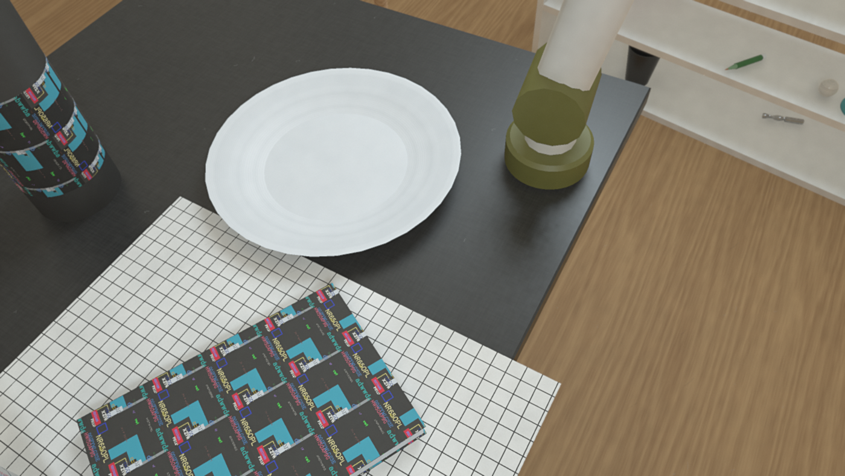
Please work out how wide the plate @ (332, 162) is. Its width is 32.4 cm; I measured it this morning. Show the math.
Real size ≈ 32.4 cm (your figure)
There's nothing to calculate: the width is 32.4 cm.
